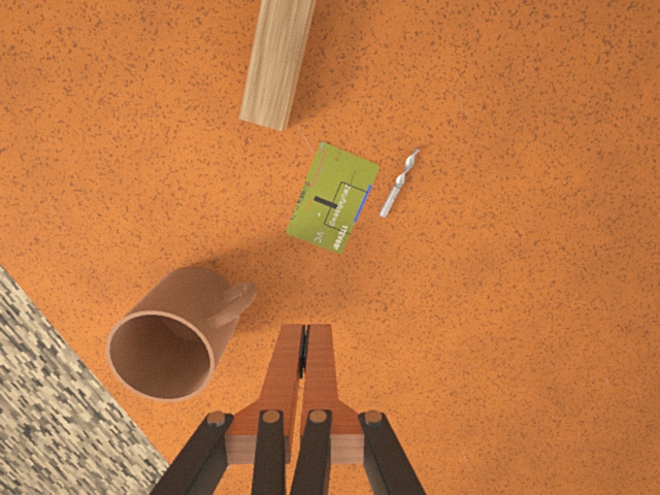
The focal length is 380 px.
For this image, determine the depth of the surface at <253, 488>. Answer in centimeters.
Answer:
8.5
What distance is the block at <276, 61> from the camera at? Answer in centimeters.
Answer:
26.9
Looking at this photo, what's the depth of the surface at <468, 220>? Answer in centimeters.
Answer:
33.6
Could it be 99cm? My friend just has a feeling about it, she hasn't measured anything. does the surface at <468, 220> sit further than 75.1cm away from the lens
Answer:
no
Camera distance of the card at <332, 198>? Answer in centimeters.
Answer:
33.1
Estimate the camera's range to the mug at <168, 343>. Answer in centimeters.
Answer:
36.1
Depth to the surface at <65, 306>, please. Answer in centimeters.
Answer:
37.3
